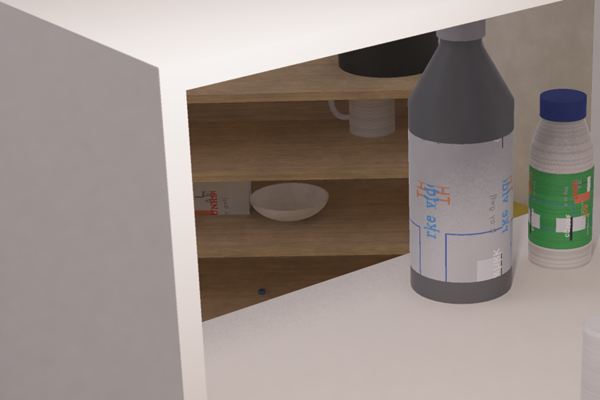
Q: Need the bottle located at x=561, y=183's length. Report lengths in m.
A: 0.119 m
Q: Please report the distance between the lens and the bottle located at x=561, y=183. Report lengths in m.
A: 0.993 m
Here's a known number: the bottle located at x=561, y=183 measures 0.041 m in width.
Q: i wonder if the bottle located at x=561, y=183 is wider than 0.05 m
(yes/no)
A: no
